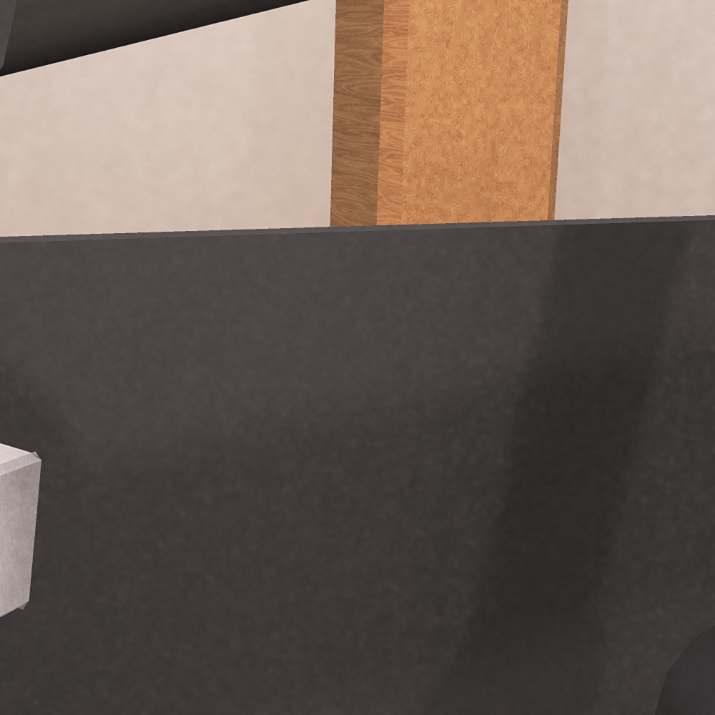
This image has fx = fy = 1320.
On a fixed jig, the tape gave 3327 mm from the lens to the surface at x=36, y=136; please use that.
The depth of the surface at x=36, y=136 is 3327 mm.
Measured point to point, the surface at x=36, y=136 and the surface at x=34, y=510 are 3038 mm apart.
